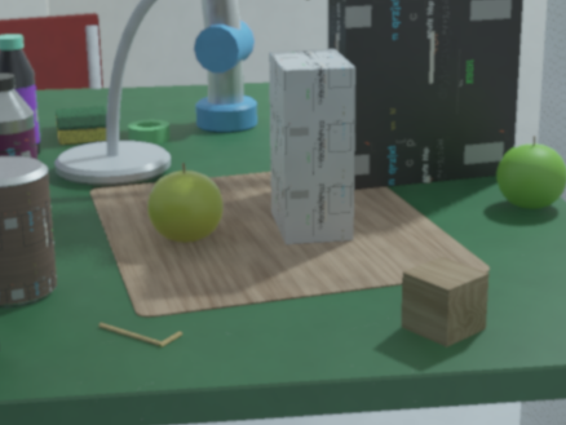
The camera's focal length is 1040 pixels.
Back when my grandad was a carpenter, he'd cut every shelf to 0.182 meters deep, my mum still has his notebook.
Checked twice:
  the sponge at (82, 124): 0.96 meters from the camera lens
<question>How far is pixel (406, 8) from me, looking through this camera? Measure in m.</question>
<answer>Approximately 0.781 meters</answer>
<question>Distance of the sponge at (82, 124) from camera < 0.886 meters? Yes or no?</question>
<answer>No</answer>
